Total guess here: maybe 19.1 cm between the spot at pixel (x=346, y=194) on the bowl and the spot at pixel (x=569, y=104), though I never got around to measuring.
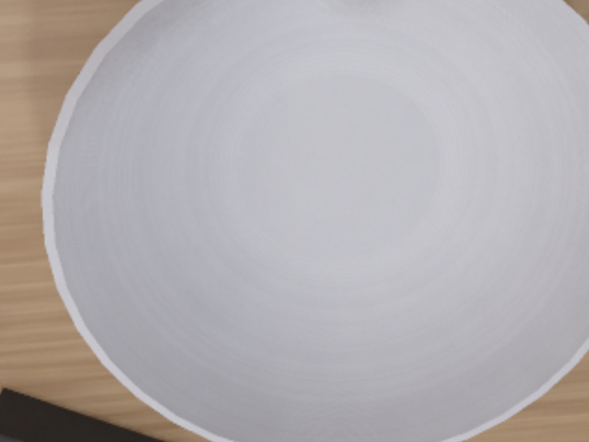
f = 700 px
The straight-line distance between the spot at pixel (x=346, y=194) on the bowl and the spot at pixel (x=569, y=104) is 8.9 cm.
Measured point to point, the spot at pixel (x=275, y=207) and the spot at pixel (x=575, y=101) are 11.6 cm apart.
